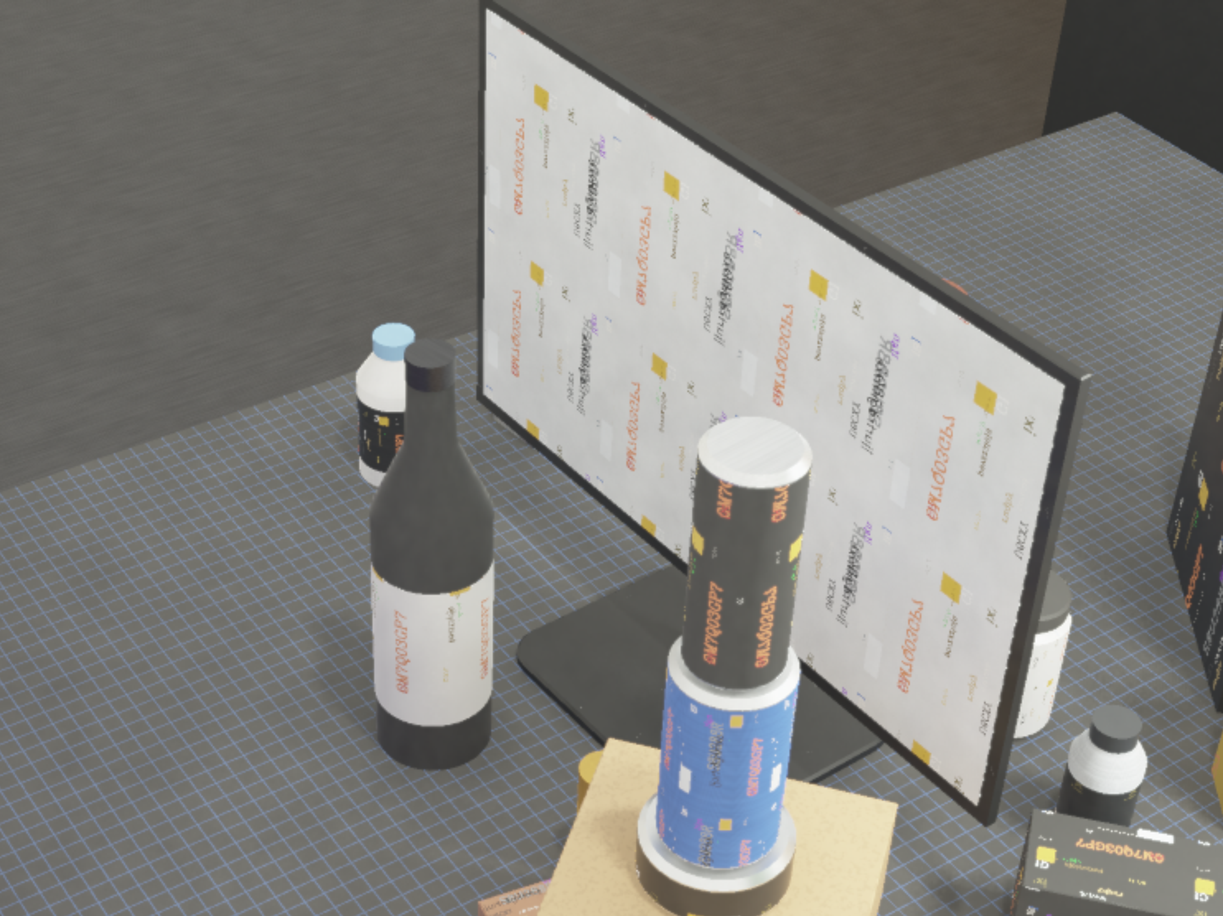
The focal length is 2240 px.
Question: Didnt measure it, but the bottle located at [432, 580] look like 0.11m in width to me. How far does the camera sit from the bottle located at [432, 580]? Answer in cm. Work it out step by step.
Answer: Real size ≈ 7.3 cm
Opposite edges: (371, 554), (492, 554)
Apparent size = 492 - 371 = 121 px
Depth = focal length · real size / apparent size = 2240 · 7.3 / 121 = 135.1 cm
